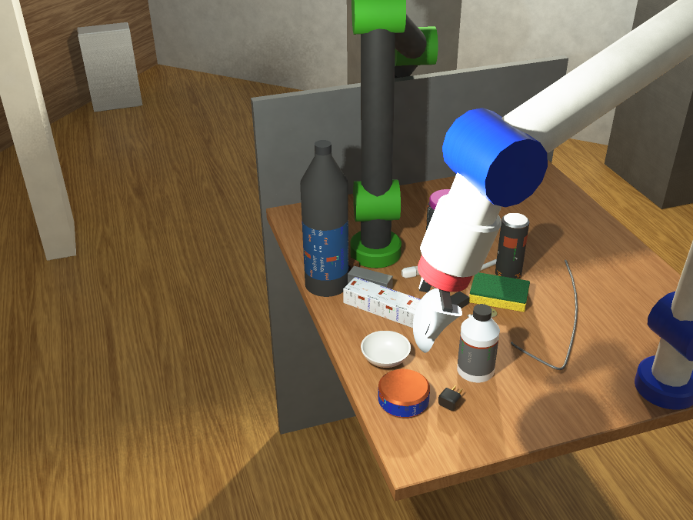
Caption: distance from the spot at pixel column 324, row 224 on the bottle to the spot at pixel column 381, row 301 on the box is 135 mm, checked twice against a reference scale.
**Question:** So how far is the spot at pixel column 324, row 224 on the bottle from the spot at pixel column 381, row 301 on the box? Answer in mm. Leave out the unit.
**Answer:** 135

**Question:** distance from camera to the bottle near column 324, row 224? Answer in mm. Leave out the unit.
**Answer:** 1077

